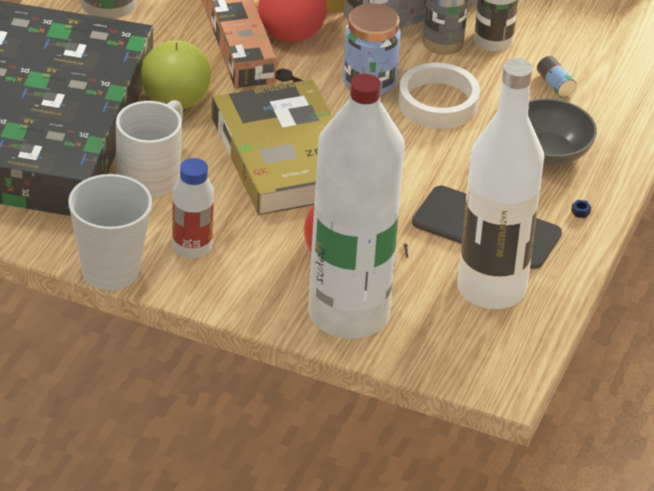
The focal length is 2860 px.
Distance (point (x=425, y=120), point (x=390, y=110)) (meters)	0.05
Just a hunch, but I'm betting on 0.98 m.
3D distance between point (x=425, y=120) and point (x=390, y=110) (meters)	0.05
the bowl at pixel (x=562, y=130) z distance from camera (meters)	3.3
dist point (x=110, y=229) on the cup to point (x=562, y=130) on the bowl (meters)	0.6
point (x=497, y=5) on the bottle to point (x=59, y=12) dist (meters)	0.51
